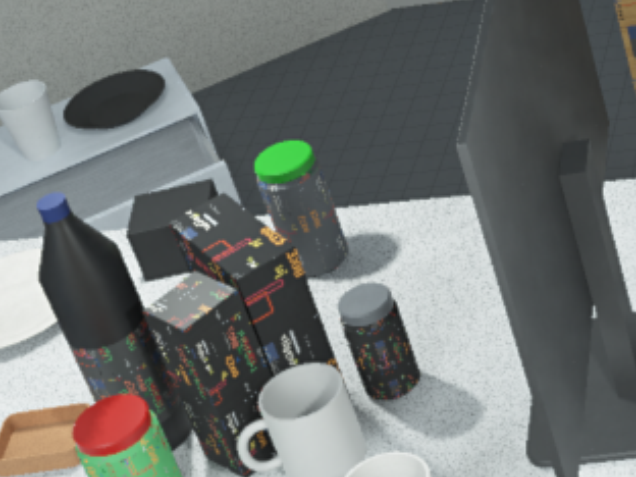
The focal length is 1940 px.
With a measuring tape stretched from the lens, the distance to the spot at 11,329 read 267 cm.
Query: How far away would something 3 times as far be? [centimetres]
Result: 801 cm.
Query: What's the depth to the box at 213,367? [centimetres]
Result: 218 cm.
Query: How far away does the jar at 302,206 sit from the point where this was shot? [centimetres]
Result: 250 cm.
